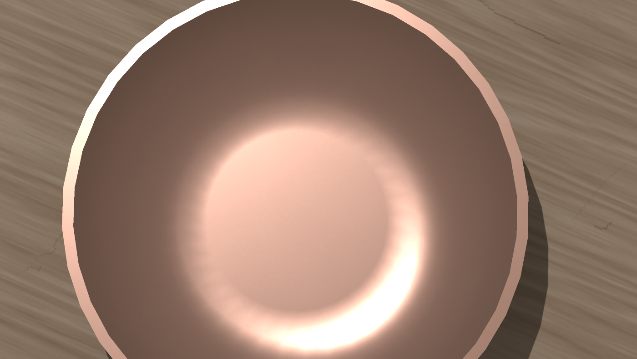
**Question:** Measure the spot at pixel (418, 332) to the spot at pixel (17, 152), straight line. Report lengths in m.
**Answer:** About 0.122 meters.

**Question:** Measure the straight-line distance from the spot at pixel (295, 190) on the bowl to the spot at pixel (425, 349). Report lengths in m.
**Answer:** About 0.057 meters.

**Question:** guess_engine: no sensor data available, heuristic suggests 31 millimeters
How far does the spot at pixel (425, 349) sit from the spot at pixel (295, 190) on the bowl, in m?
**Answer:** About 0.057 meters.

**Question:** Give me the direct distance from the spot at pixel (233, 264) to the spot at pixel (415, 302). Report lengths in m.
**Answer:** About 0.051 meters.

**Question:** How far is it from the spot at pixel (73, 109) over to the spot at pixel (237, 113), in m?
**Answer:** About 0.046 meters.

